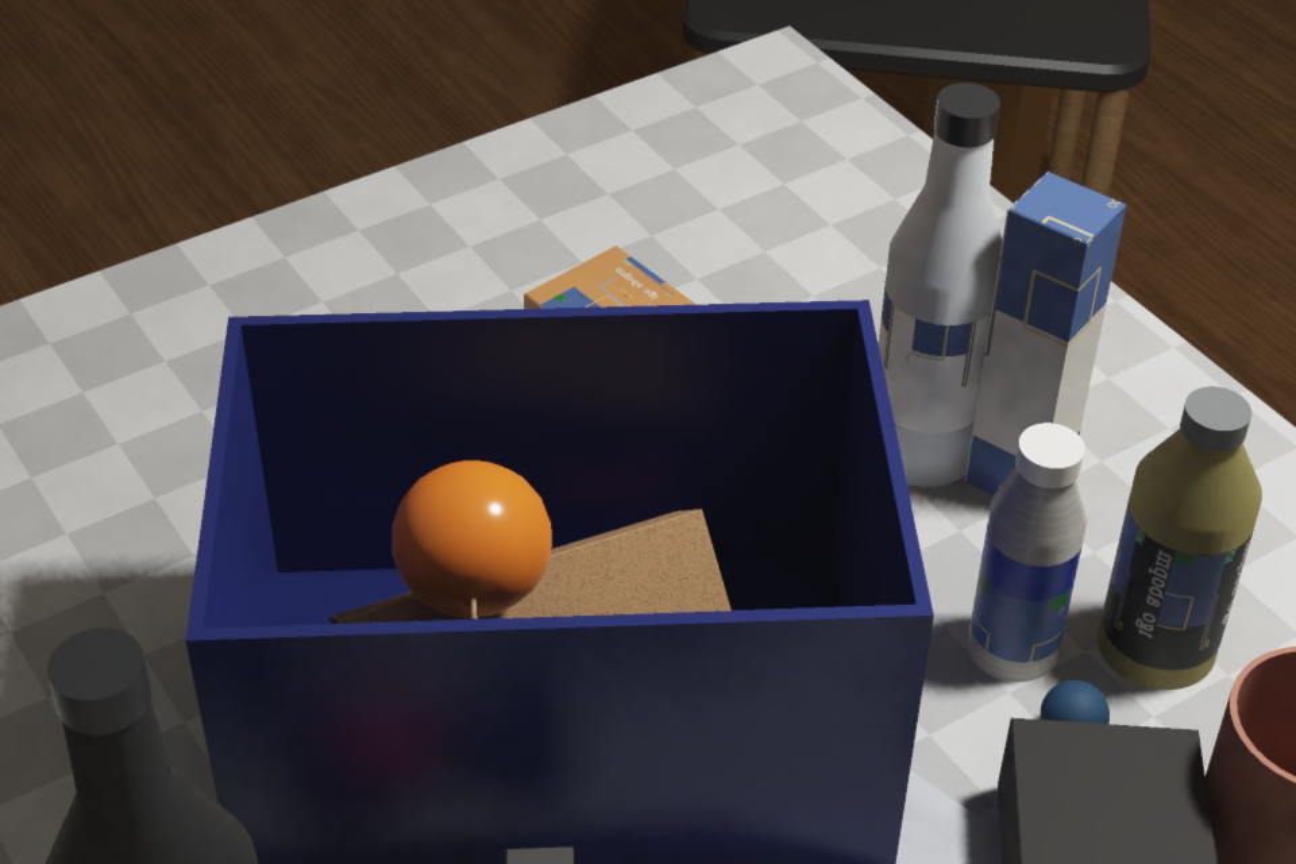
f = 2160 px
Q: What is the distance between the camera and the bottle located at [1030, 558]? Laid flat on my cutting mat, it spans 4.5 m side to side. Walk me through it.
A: 4.5 m can't be right, so I'll go by the picture.
Actual size ≈ 4.5 cm
Edge pixels: (984, 542), (1078, 562)
Size in pixels = sqrt((1078 - 984)^2 + (562 - 542)^2) = 96 px
Distance from the camera = focal length * actual size / size in pixels = 2160 * 4.5 / 96 = 101.2 cm
